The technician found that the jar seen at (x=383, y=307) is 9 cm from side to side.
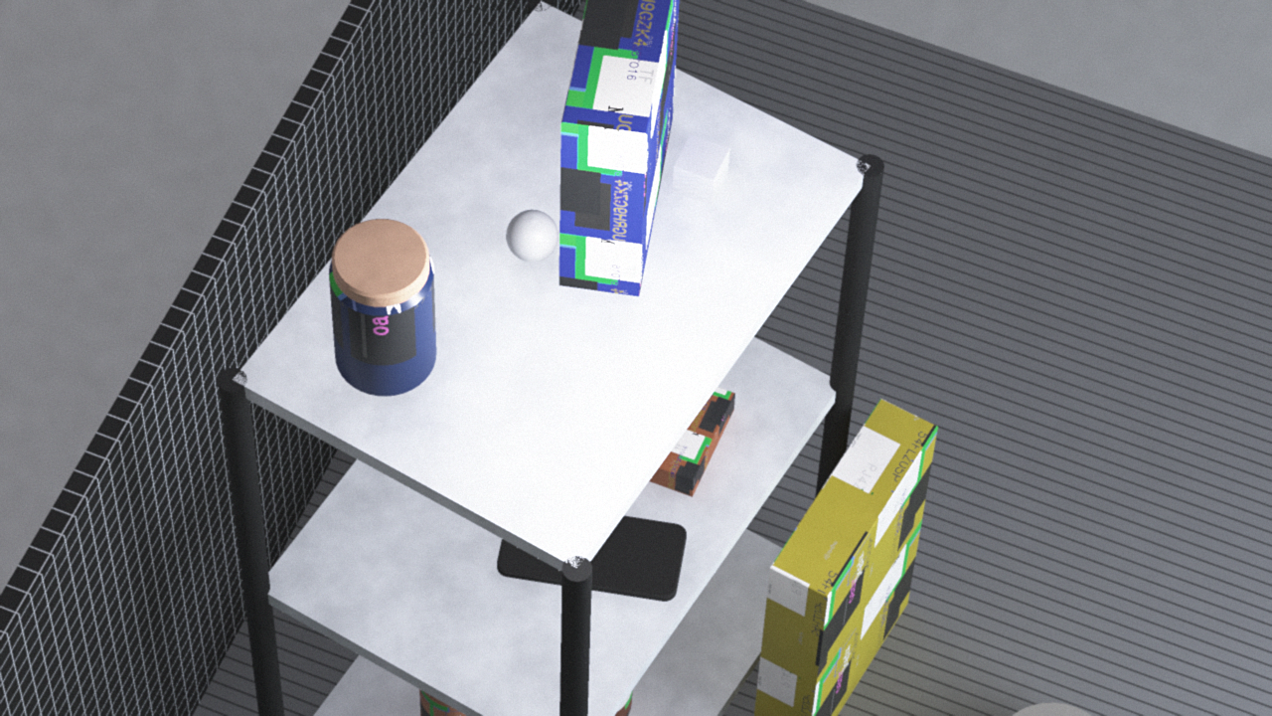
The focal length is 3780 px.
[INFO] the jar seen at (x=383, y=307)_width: 9 cm.
